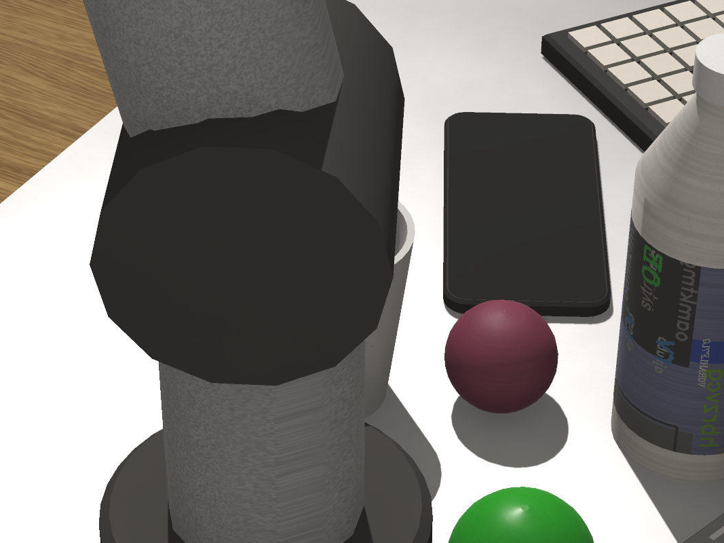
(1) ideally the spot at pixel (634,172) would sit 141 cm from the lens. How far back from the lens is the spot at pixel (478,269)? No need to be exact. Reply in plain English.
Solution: Roughly 96 cm.
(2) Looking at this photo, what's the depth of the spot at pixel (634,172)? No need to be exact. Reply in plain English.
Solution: Close to 103 cm.
